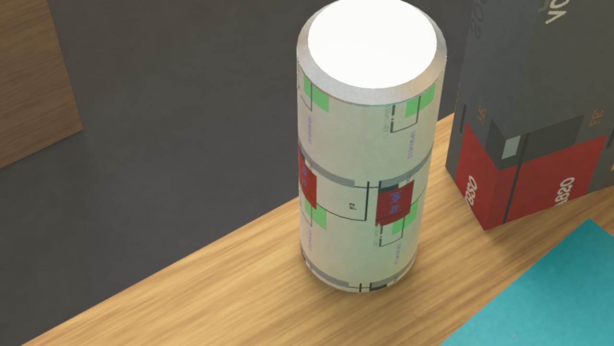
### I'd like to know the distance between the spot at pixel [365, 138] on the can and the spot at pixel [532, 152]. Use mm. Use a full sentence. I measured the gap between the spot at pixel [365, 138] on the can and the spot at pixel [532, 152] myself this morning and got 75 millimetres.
Taking depth into account, the spot at pixel [365, 138] on the can and the spot at pixel [532, 152] are 75 millimetres apart.

